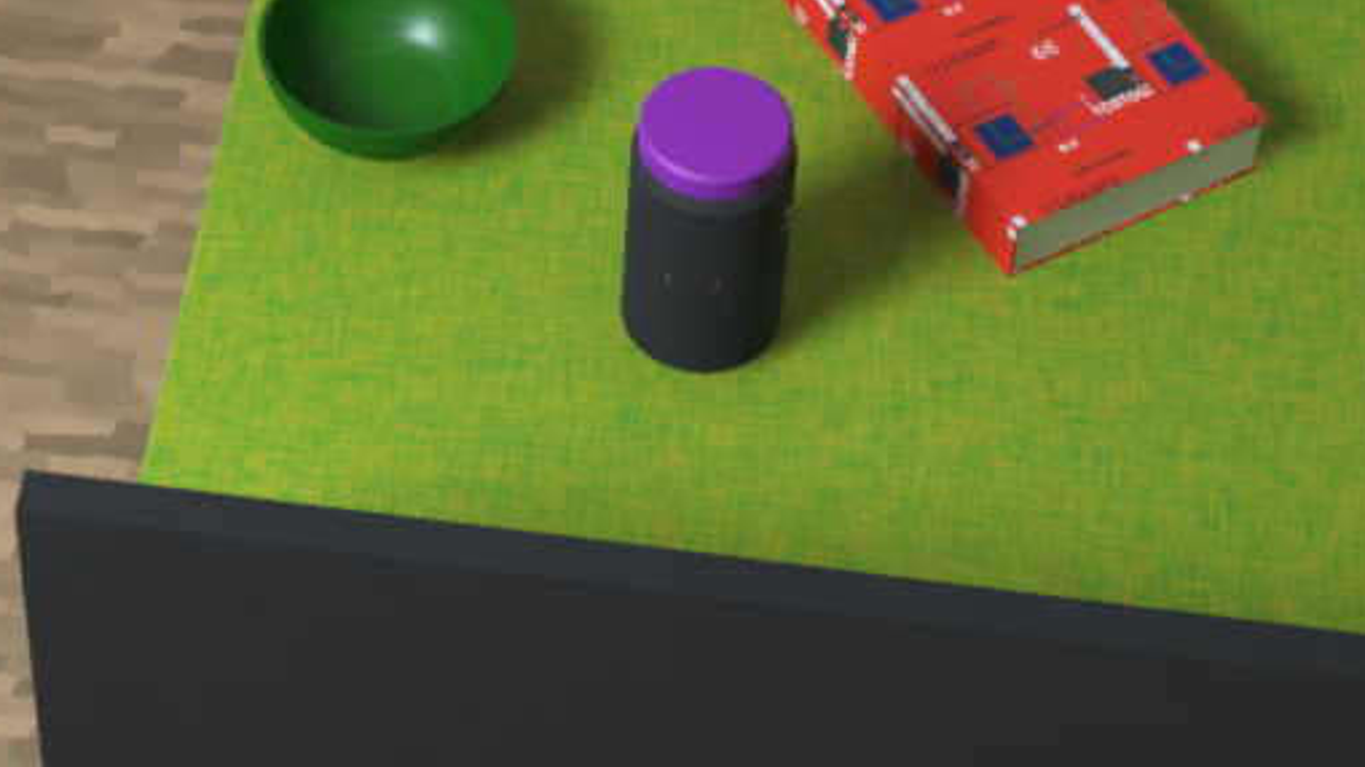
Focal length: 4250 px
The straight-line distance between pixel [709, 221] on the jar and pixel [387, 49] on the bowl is 0.26 metres.
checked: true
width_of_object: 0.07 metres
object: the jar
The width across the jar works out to 0.07 metres.
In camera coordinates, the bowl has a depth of 2.04 metres.
